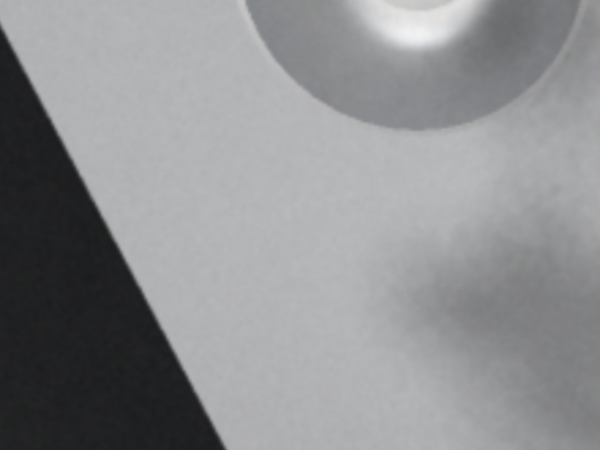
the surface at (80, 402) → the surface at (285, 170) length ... 43 cm.
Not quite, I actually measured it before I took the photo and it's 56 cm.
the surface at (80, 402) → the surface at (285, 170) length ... 56 cm.
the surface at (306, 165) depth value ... 59 cm.
